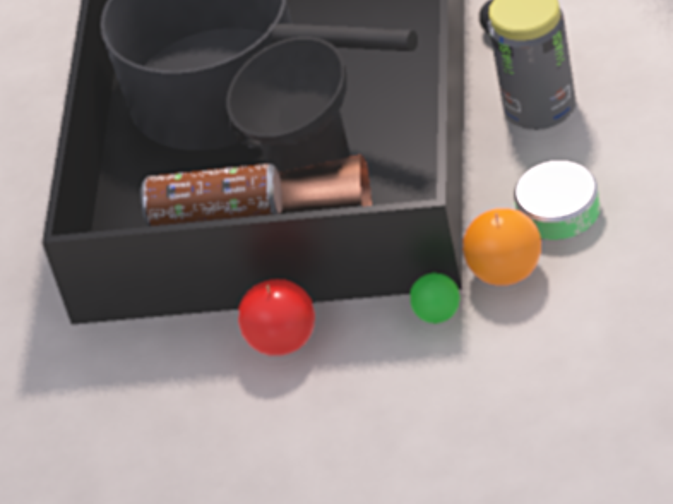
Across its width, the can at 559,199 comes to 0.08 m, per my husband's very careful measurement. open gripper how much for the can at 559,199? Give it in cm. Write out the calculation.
True size = 8.0 cm (given)
There's nothing to calculate: the width is 8.0 cm.
